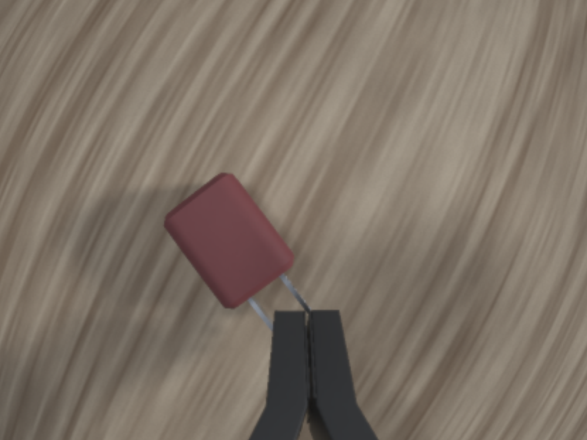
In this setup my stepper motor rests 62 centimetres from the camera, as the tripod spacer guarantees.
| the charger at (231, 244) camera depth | 11.6 centimetres |
